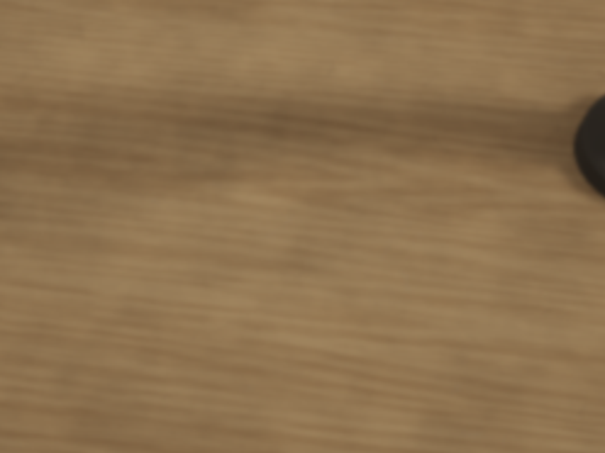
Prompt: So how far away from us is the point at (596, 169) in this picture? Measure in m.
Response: 0.543 m, roughly.

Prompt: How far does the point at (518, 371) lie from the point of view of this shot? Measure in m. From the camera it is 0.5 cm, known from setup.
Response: I think there's been a mix-up: it looks like 0.498 m, not 0.5 cm.

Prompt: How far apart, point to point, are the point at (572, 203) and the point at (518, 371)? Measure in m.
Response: Somewhere around 0.125 m.

